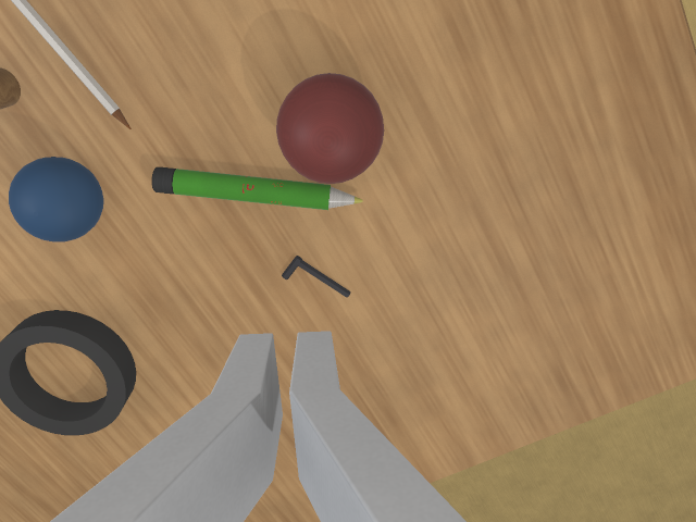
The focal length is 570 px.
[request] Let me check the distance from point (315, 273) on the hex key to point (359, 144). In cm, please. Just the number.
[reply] 12.8
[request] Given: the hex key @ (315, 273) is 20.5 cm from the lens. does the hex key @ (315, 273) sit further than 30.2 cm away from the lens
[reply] no
